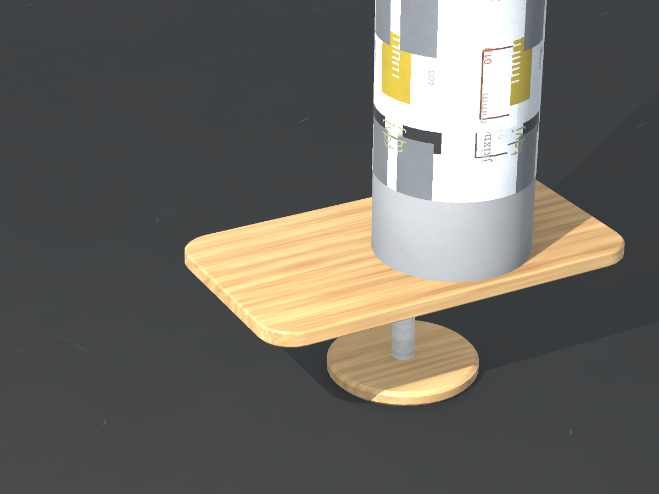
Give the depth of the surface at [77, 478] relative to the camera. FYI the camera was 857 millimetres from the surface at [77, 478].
857 millimetres
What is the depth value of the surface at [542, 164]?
1182 millimetres
